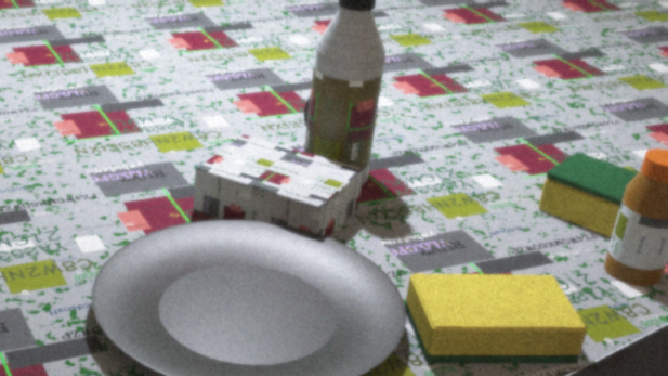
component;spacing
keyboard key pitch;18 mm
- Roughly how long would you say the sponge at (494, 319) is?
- 112 mm.
